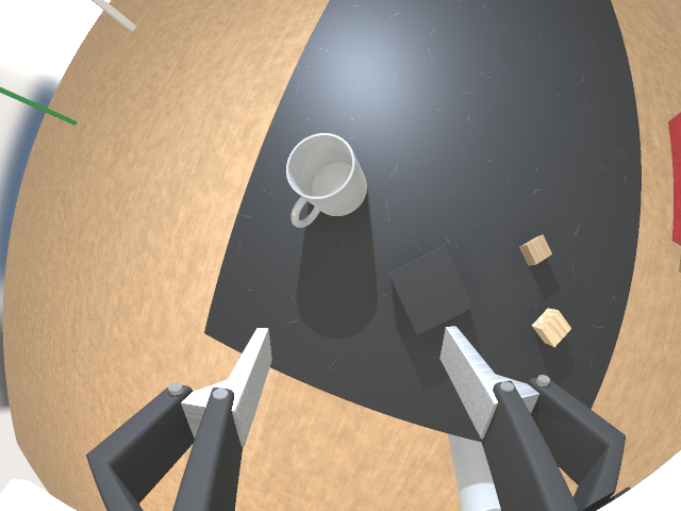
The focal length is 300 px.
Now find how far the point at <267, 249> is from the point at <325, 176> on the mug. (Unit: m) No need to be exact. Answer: 0.14
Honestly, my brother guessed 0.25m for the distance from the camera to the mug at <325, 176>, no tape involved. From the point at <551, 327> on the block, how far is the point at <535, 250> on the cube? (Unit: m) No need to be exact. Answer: 0.1
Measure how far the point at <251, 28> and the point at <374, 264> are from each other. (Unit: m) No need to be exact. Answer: 1.78
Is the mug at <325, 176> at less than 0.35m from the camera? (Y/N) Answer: N.
